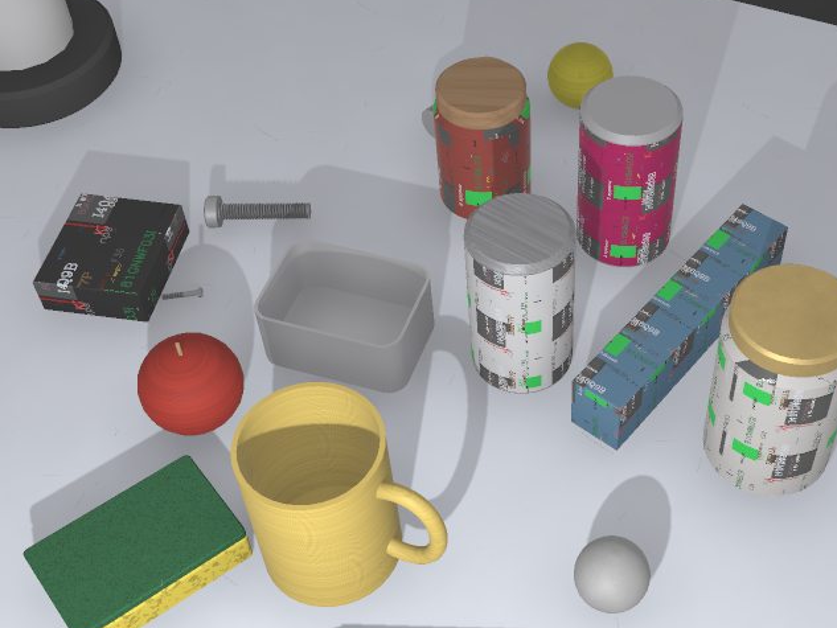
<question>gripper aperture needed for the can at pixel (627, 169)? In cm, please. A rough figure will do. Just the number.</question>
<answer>6</answer>
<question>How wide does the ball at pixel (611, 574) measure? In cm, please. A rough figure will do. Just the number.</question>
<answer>4</answer>
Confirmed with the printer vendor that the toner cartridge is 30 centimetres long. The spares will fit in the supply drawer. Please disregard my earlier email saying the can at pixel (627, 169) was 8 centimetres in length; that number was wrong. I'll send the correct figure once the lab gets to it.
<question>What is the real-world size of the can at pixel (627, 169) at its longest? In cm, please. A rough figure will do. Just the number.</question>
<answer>13</answer>
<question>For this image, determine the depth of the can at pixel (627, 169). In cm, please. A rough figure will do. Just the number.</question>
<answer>82</answer>
